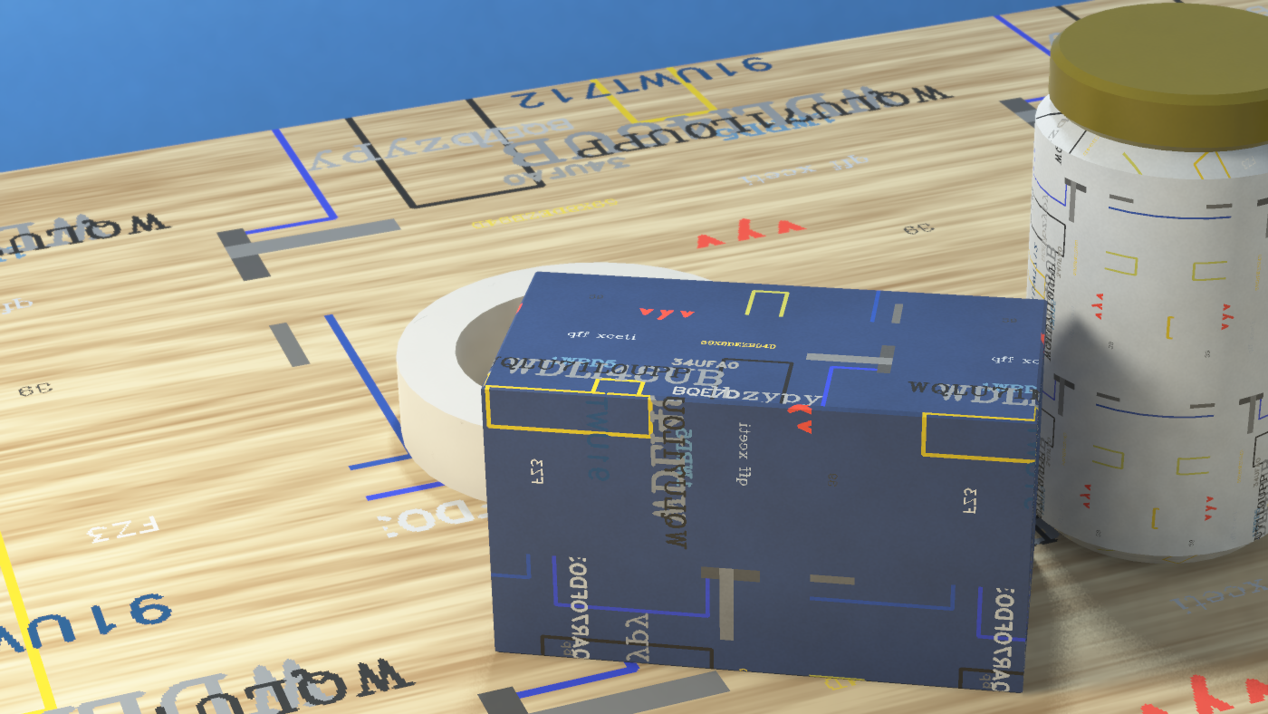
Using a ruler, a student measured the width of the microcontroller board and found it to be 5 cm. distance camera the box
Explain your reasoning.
Physical size ≈ 13.3 cm
Edge pixels: (485, 465), (1036, 496)
Size in the image = √((1036 − 485)² + (496 − 465)²) = 552 px
Focal length ≈ 2740 px
Distance = focal length × physical size ÷ size in the image = 2740 × 13.3 ÷ 552 = 66.0 cm
